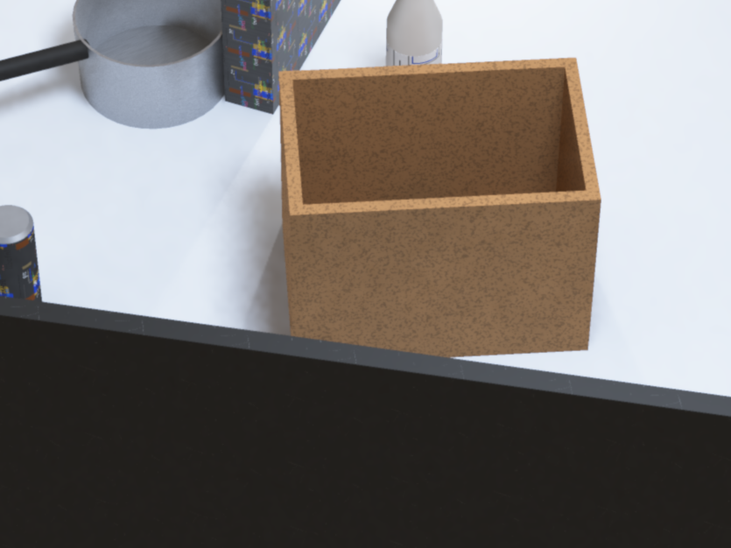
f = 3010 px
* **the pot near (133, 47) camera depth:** 3.35 m
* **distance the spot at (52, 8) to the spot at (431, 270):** 0.68 m
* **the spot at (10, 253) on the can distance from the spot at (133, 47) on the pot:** 0.44 m
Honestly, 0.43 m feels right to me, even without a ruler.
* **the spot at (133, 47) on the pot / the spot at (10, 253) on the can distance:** 0.44 m
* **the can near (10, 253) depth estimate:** 2.99 m
